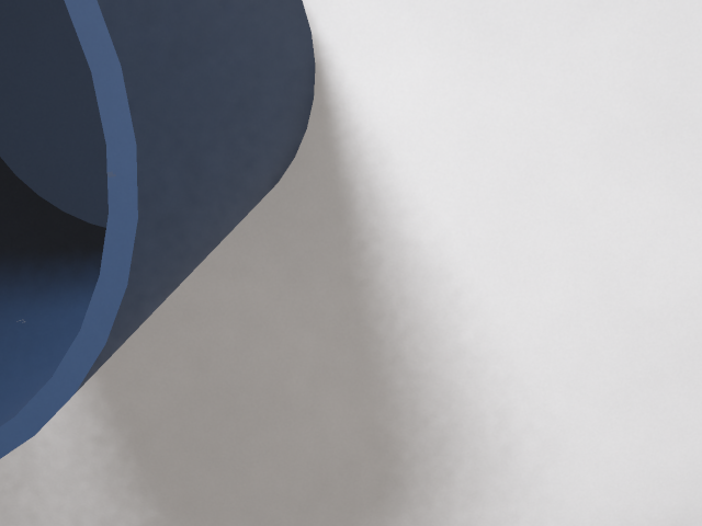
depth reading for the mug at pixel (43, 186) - 0.191 metres
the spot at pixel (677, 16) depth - 0.165 metres
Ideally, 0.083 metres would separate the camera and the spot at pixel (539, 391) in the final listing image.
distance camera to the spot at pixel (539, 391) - 0.197 metres
